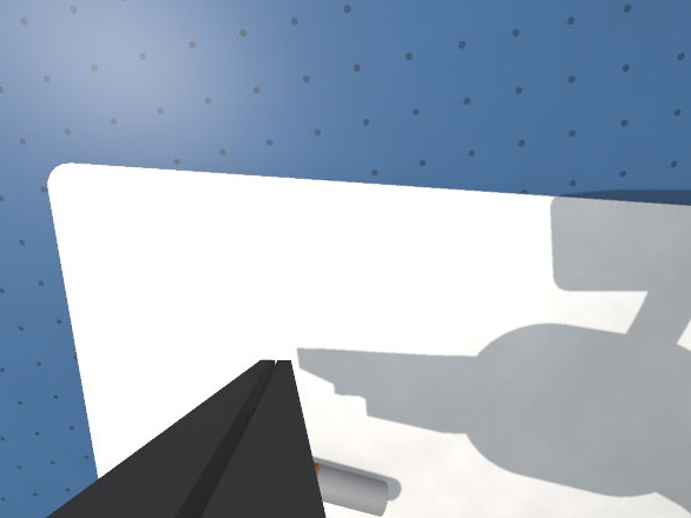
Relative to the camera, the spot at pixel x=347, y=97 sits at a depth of 13 centimeters.
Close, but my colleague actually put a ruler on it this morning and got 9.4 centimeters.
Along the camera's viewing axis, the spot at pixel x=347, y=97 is 9.4 centimeters out.
